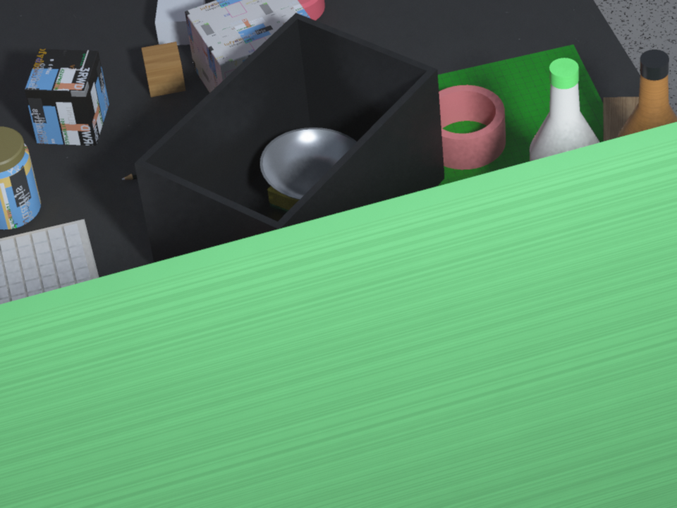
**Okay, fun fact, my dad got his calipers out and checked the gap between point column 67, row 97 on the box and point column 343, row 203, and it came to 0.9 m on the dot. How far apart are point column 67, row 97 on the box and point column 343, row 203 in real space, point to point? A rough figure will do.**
0.9 m

